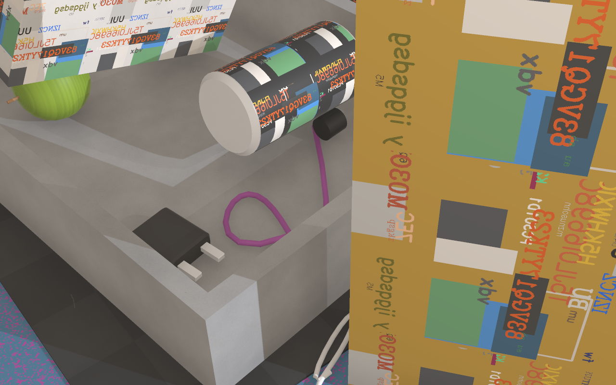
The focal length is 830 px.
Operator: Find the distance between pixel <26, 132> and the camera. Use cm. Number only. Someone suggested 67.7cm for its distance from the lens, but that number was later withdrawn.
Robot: 68.5
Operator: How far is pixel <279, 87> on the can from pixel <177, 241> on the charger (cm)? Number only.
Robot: 13
